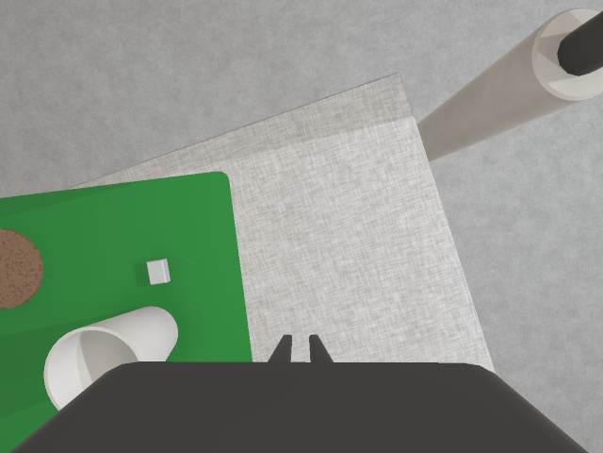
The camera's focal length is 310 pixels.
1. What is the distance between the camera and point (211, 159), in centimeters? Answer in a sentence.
Measured from the camera, point (211, 159) is 33.6 cm away.
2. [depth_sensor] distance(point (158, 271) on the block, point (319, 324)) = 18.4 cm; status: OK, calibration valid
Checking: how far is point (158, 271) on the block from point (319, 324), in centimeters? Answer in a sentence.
Measured point to point, point (158, 271) on the block and point (319, 324) are 18.4 cm apart.
